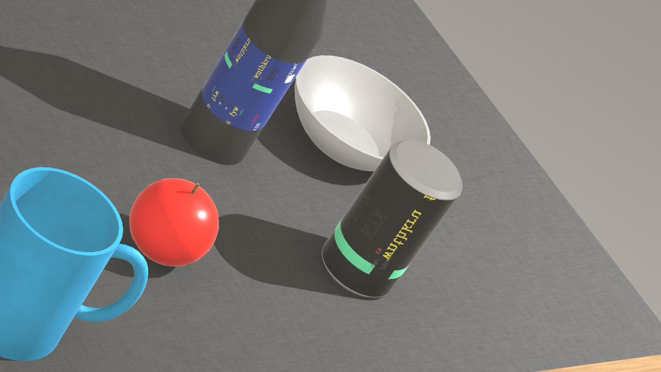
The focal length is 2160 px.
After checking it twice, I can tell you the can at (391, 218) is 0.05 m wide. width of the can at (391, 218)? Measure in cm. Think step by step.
Actual span = 5.0 cm (given)
No estimate is needed, so the answer is 5.0 cm.
